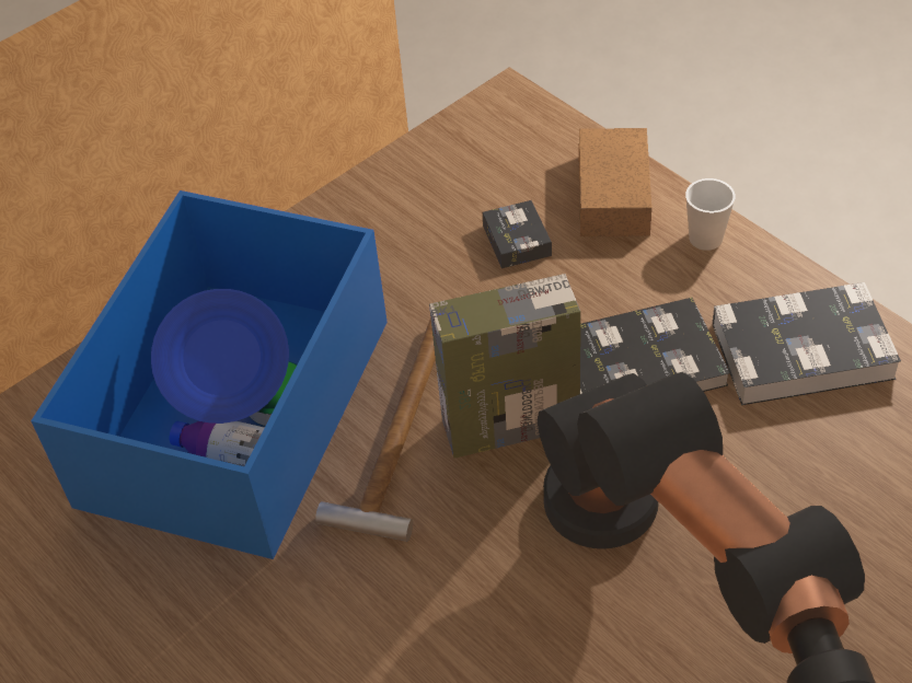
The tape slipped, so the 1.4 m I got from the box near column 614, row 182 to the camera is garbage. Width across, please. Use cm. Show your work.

Depth ≈ 198.5 cm
Opposite edges: (579, 182), (649, 182)
Span in pixels = 649 - 579 = 70 px
Focal length ≈ 1460 px
True span = depth * span in pixels / focal length = 198.5 * 70 / 1460 = 9.5 cm
